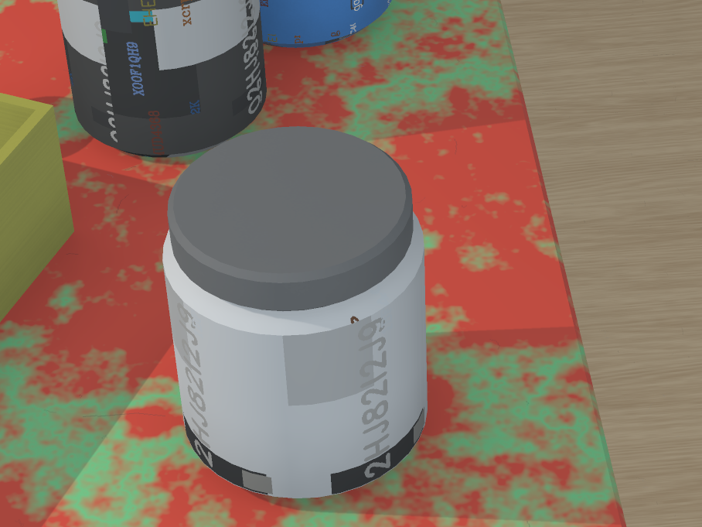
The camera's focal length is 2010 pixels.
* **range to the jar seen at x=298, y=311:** 60.1 cm
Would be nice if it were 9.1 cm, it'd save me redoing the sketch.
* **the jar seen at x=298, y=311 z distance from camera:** 60.1 cm
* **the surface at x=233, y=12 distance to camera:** 76.2 cm
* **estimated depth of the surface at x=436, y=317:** 71.9 cm
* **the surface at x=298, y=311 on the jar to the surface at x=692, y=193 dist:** 130.9 cm
